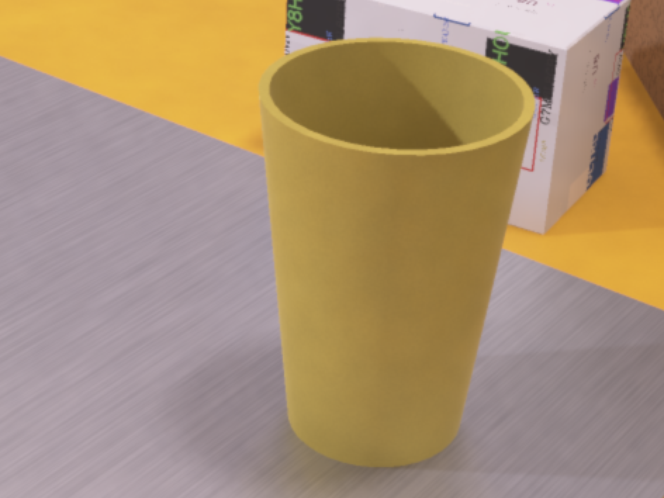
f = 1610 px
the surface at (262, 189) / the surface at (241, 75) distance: 11 cm.
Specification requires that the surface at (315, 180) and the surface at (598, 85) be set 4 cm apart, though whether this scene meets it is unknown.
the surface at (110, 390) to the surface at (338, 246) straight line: 11 cm.
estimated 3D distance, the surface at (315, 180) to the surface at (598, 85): 22 cm.
